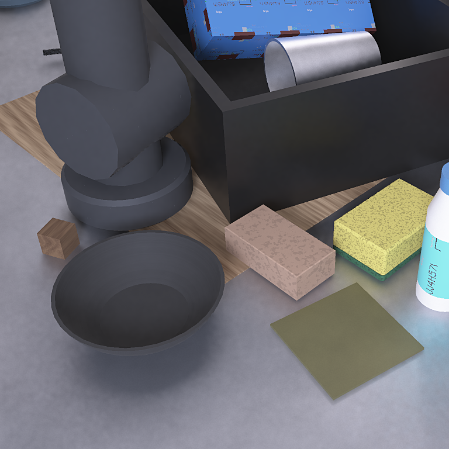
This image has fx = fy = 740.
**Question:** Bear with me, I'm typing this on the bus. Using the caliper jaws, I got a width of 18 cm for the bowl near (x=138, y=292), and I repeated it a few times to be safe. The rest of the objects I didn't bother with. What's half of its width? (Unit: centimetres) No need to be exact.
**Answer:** 9 cm

